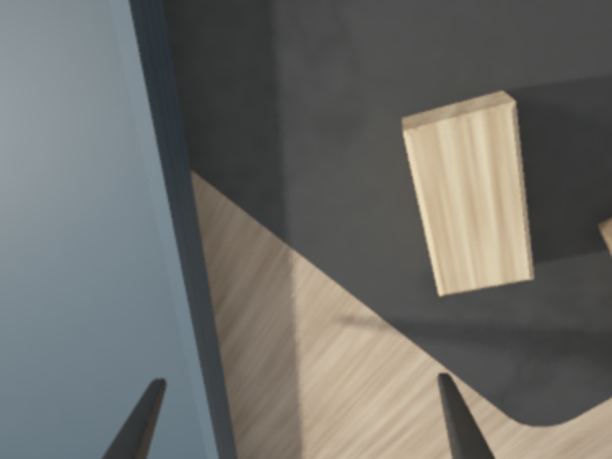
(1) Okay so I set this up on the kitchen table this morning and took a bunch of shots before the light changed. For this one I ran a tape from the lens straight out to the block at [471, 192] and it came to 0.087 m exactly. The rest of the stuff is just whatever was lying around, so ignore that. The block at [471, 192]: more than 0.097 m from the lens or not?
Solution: no
